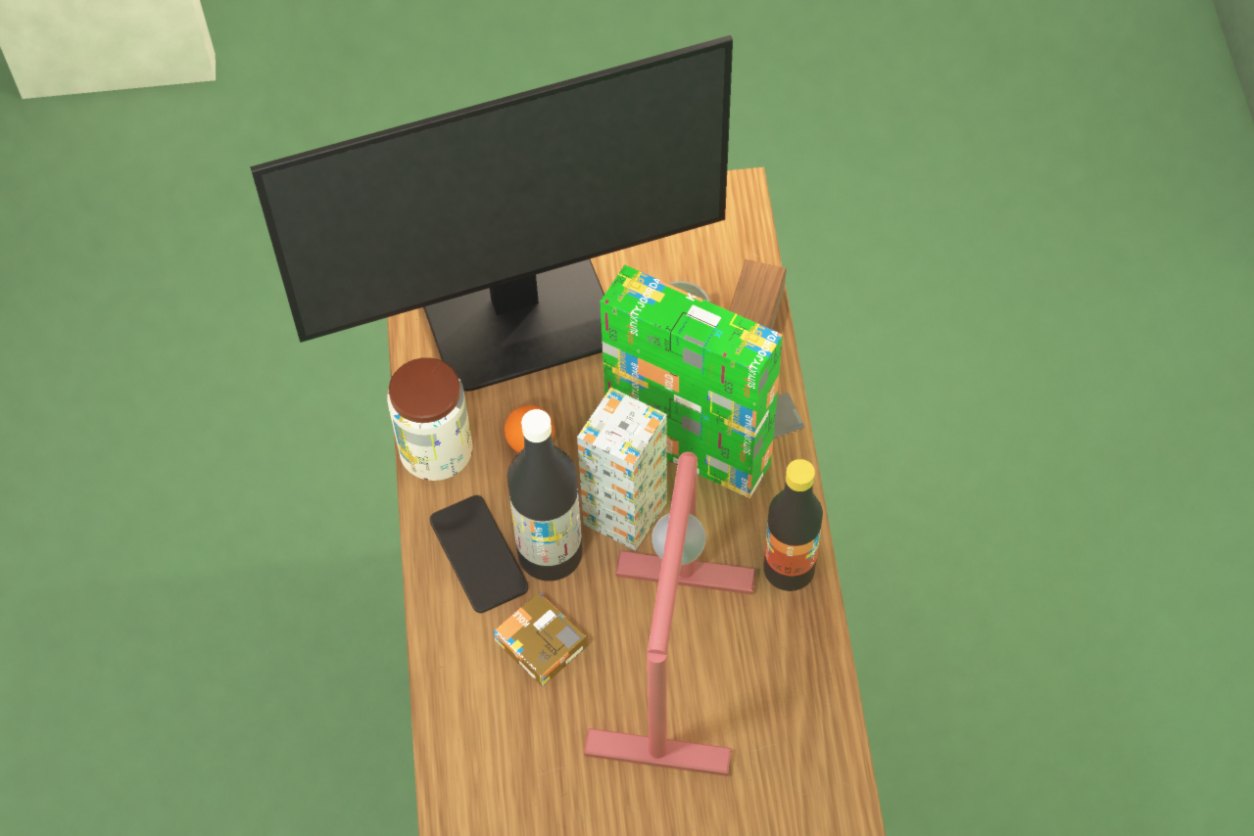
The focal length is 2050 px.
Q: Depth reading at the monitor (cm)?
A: 236 cm
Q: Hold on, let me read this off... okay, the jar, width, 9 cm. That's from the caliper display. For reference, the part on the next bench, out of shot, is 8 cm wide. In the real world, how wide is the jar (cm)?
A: 9 cm
